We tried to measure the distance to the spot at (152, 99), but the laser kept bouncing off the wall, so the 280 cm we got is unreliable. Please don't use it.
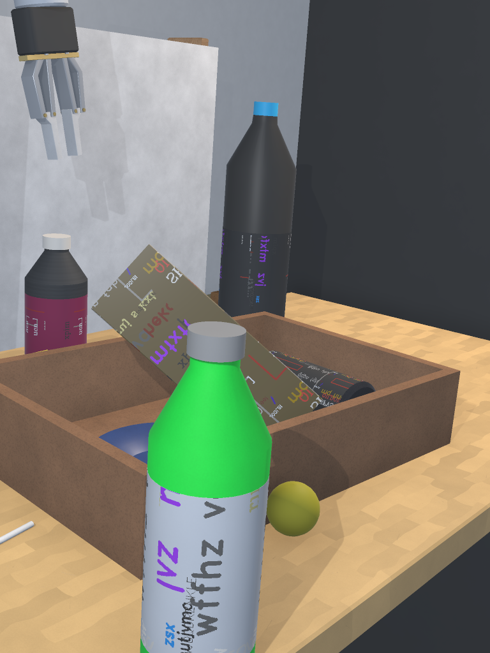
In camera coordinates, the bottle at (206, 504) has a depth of 40.5 cm.
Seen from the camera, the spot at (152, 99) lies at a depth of 136.8 cm.
